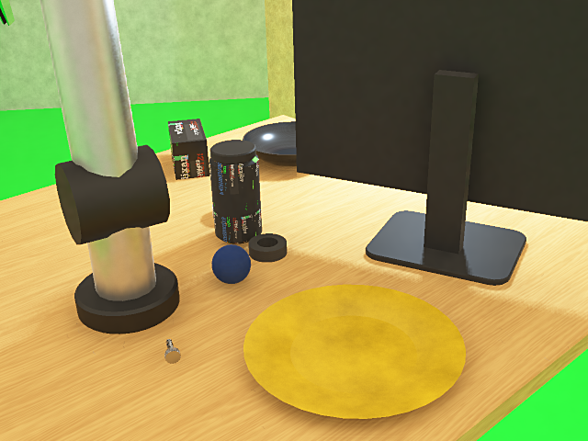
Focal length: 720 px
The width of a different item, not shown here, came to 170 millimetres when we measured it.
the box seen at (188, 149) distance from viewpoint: 1371 millimetres
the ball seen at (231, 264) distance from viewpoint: 1011 millimetres
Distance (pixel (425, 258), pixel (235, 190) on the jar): 306 millimetres
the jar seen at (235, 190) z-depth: 1105 millimetres
